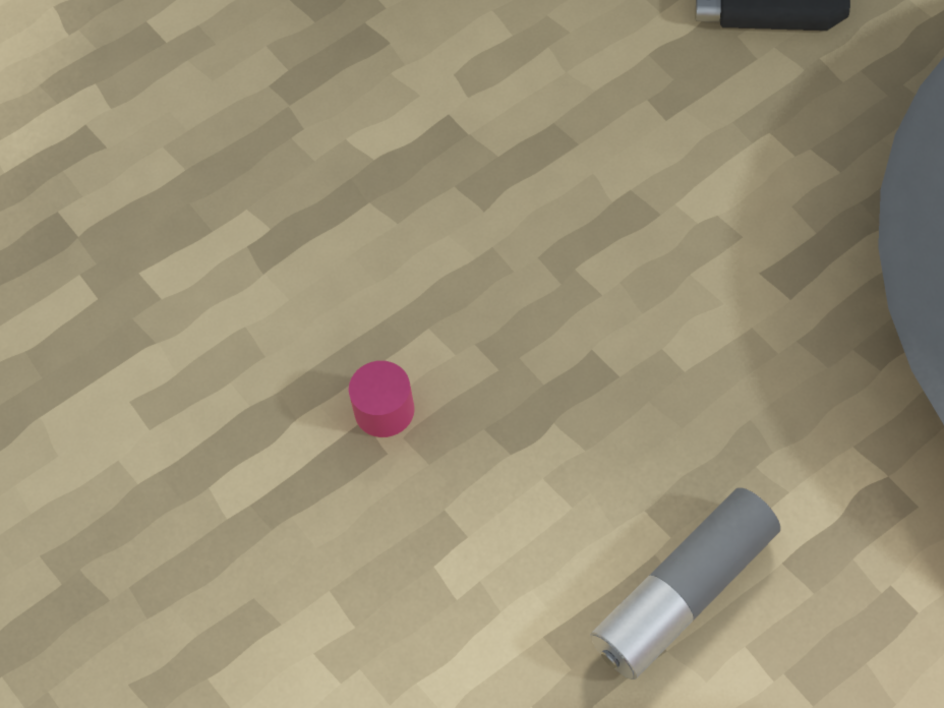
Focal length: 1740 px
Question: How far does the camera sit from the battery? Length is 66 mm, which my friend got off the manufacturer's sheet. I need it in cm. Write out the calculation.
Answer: True size ~ 6.6 cm (from the question)
Opposite edges: (606, 662), (765, 503)
Size in the image = sqrt((765 - 606)**2 + (662 - 503)**2) = 225 px
Distance = focal length * true size / size in the image = 1740 * 6.6 / 225 = 51.0 cm
